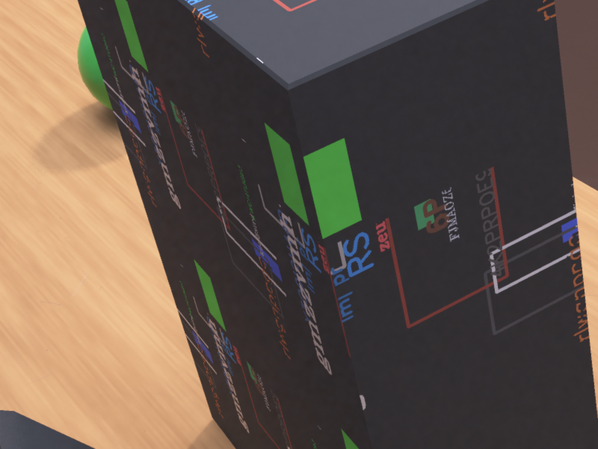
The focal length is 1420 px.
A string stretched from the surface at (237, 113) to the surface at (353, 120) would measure 37 millimeters.
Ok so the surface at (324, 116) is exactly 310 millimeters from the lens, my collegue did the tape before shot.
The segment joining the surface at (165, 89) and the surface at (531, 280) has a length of 115 millimeters.
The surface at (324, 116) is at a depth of 310 millimeters.
